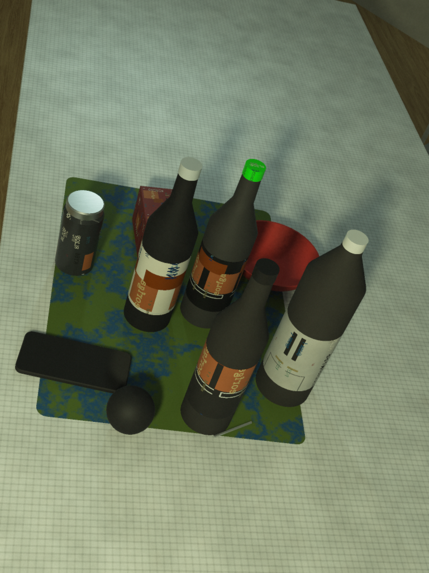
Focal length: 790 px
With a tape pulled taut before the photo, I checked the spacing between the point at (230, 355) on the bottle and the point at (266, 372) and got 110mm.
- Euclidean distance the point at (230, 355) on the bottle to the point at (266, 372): 110mm.
